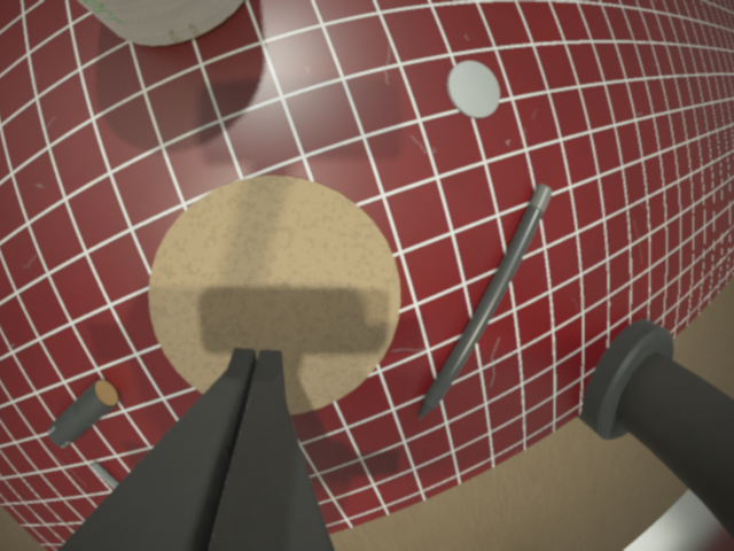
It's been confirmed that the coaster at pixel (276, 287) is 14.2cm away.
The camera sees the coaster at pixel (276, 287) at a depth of 14.2cm.
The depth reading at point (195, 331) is 13.8cm.
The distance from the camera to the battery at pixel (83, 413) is 12.3cm.
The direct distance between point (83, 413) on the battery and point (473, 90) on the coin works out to 23.4cm.
